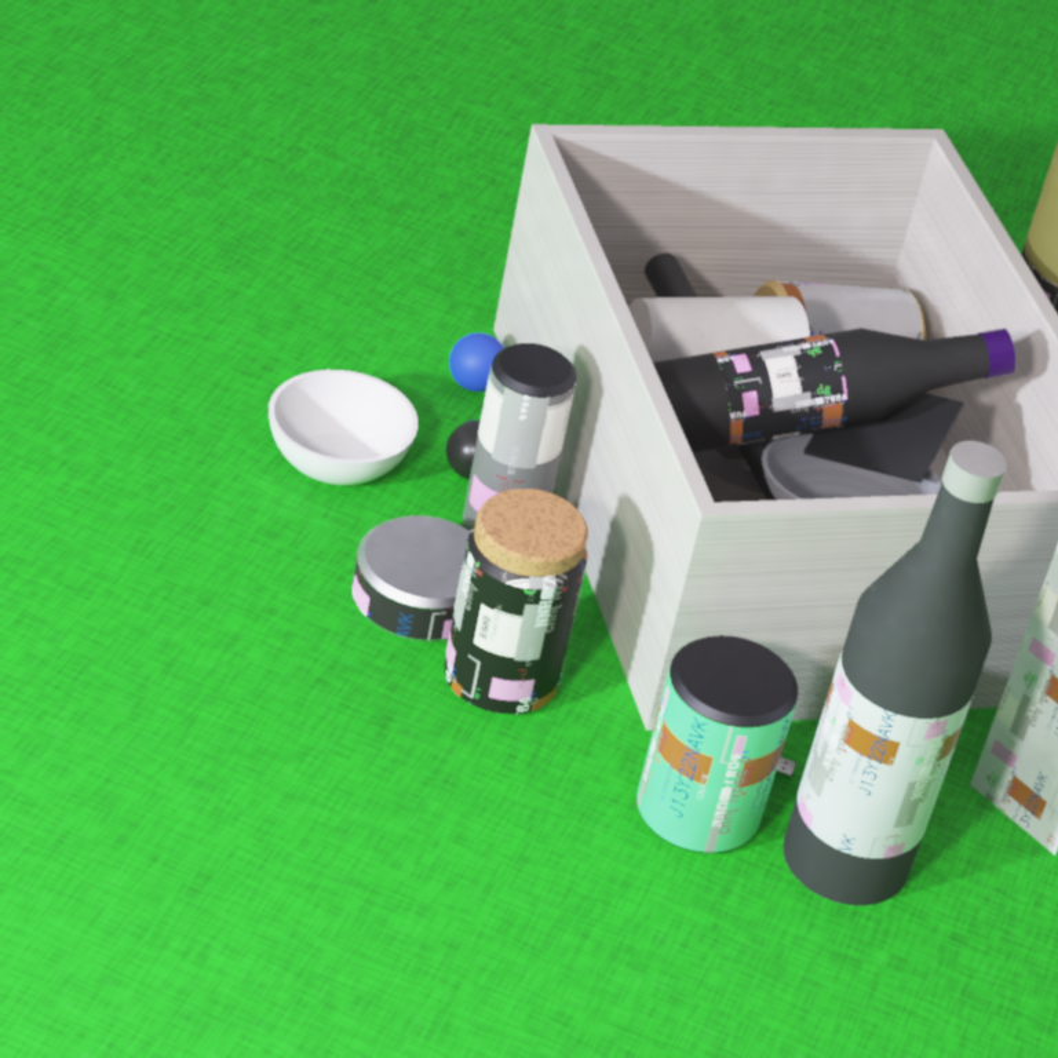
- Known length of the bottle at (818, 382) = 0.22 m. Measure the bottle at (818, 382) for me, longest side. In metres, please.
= 0.22
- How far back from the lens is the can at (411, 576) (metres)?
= 1.67
